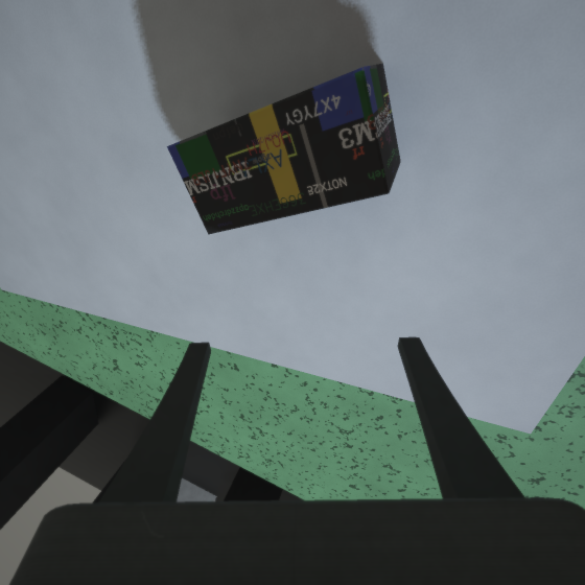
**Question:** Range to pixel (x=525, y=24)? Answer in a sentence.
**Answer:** Pixel (x=525, y=24) has a depth from the camera of 4.8 inches.

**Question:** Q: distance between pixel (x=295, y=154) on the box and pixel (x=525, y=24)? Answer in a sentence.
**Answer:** A string stretched from pixel (x=295, y=154) on the box to pixel (x=525, y=24) would measure 3.7 inches.

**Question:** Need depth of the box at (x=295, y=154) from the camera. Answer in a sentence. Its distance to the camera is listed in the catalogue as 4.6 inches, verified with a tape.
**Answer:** The range from the camera to the box at (x=295, y=154) is 4.6 inches.

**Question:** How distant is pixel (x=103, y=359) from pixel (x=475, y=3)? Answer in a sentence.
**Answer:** In the real scene, pixel (x=475, y=3) and pixel (x=103, y=359) are separated by 14.5 inches, point to point.

